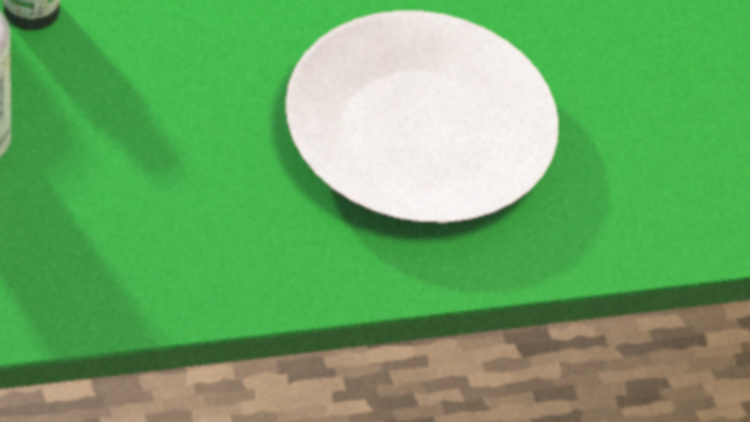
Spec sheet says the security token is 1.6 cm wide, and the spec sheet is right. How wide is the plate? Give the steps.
Depth ~ 158.6 cm
Opposite edges: (288, 115), (555, 115)
Apparent size = 555 - 288 = 267 px
Focal length ~ 2170 px
Real size = depth * apparent size / focal length = 158.6 * 267 / 2170 = 19.5 cm
